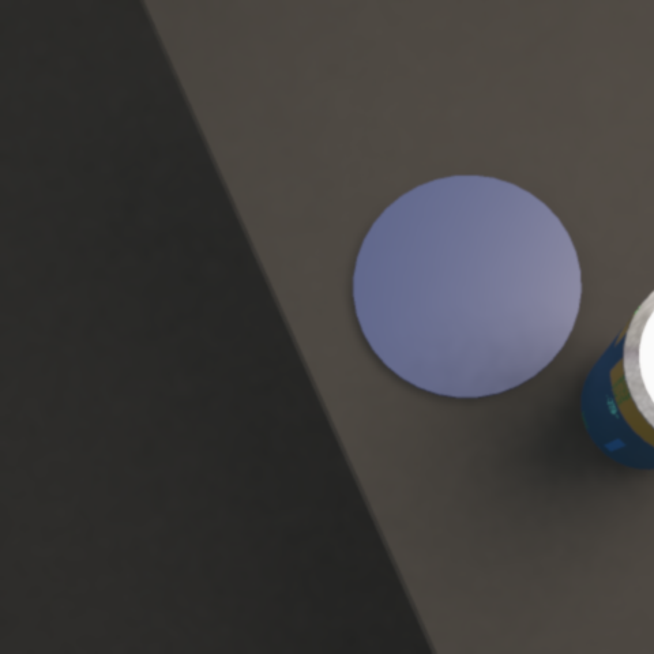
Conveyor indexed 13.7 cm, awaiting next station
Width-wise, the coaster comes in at 9.7 cm.
